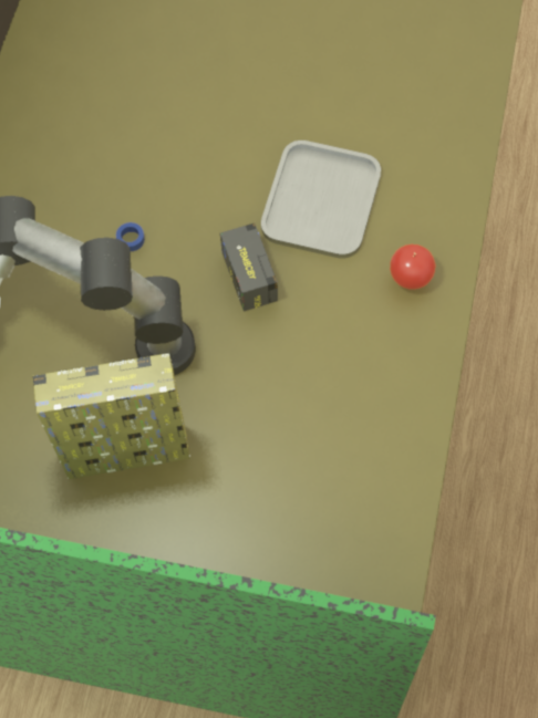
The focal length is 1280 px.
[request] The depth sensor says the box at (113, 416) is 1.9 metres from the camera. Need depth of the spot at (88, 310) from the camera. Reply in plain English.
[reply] The camera sees the spot at (88, 310) at a depth of 2.23 metres.
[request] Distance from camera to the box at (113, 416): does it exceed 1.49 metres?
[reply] yes
